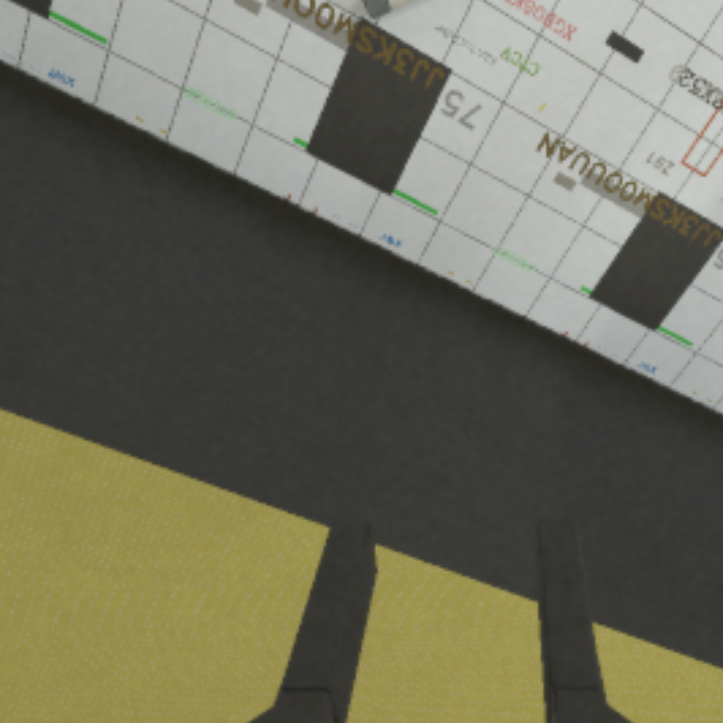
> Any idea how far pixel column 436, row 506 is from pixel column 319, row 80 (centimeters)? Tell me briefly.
The distance from pixel column 436, row 506 to pixel column 319, row 80 is 22 centimeters.
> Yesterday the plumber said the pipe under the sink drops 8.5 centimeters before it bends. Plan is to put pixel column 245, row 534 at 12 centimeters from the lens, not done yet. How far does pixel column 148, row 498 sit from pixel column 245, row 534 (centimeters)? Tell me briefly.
A string stretched from pixel column 245, row 534 to pixel column 148, row 498 would measure 21 centimeters.
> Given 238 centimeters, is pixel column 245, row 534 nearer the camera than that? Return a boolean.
true
